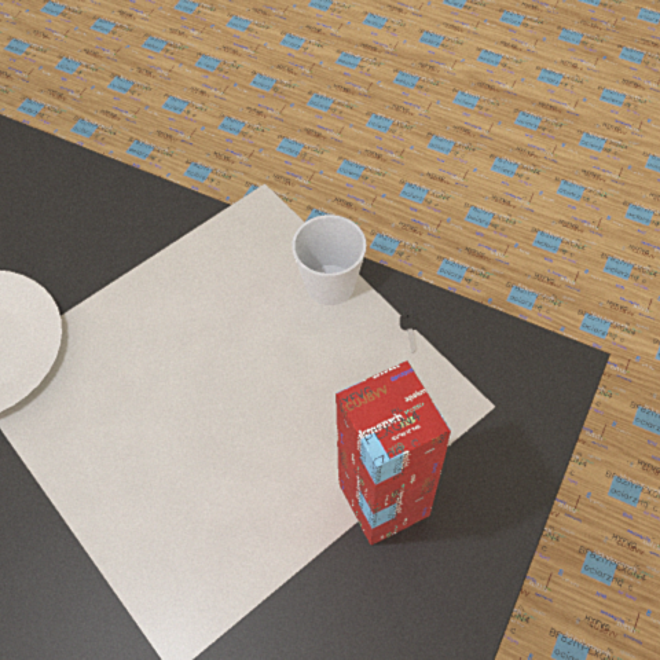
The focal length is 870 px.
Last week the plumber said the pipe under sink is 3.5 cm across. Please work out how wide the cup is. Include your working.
Depth ≈ 99.0 cm
Edge pixels: (296, 260), (362, 260)
Apparent size = 362 − 296 = 66 px
Physical size = depth × apparent size ÷ focal length = 99.0 × 66 ÷ 870 = 7.5 cm
